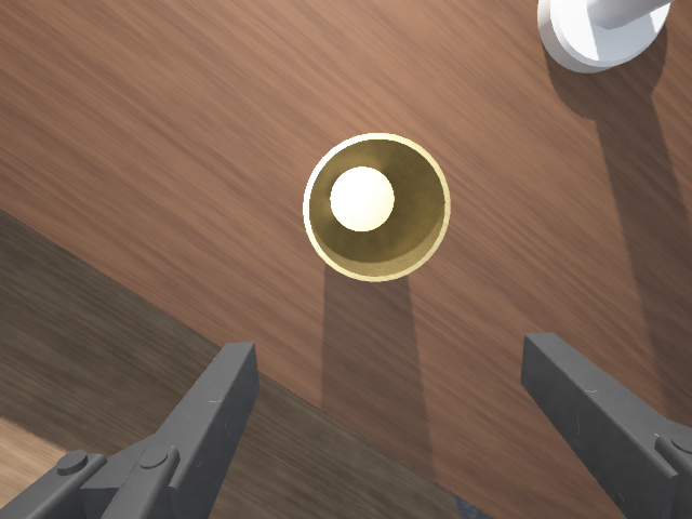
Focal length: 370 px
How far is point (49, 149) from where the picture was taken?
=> 29 centimetres
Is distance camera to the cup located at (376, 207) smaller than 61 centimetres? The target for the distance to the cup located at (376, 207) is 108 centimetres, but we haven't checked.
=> yes
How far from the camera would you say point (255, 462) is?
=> 71 centimetres
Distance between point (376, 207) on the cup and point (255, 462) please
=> 62 centimetres
